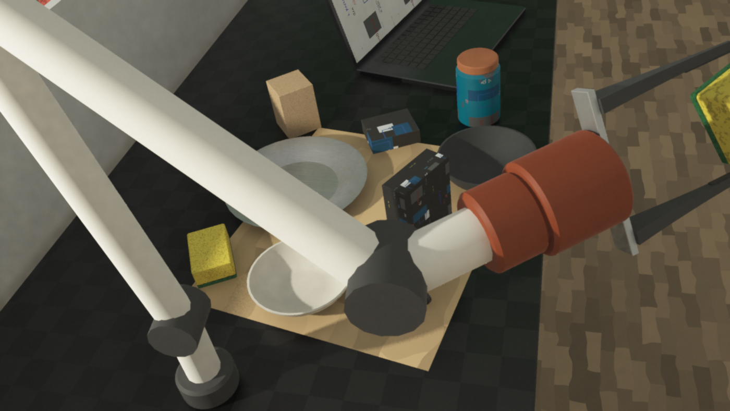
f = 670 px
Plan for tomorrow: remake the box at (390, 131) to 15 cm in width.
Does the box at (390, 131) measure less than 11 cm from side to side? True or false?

true

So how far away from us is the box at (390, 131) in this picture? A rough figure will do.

approximately 114 cm

